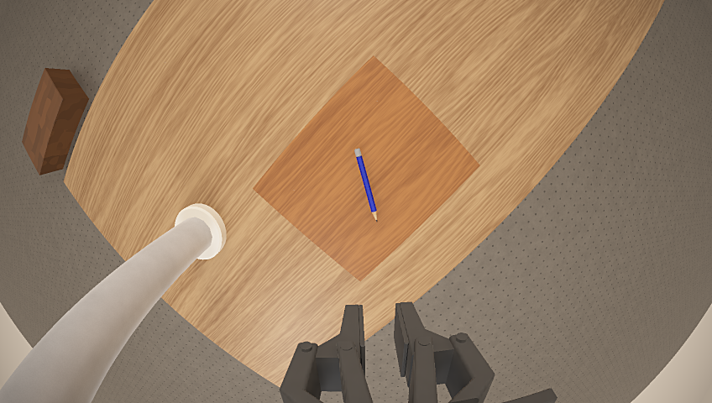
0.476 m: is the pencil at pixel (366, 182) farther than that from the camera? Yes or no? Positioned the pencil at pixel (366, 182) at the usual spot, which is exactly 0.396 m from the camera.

no

